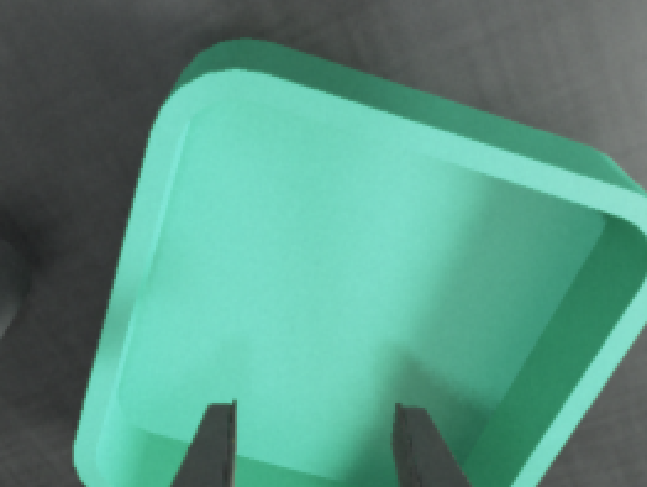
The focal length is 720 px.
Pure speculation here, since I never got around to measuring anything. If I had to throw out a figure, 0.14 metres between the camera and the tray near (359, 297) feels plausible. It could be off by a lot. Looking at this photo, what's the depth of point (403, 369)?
0.189 metres.
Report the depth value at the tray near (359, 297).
0.179 metres.
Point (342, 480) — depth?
0.207 metres.
